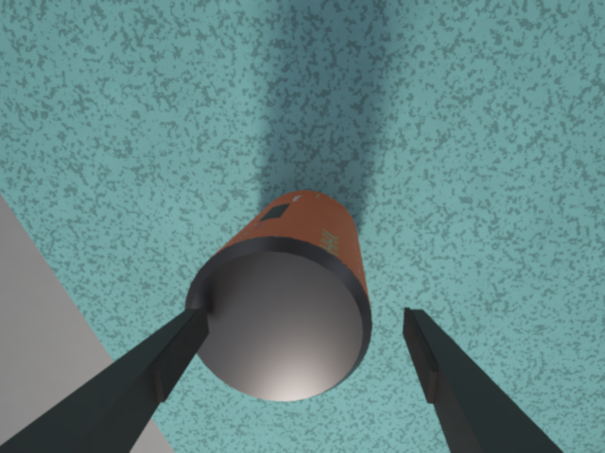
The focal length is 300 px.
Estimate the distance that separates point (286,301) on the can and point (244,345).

about 3 centimetres

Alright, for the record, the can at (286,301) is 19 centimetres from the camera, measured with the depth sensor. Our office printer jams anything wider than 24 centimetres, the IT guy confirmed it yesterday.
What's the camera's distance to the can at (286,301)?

19 centimetres

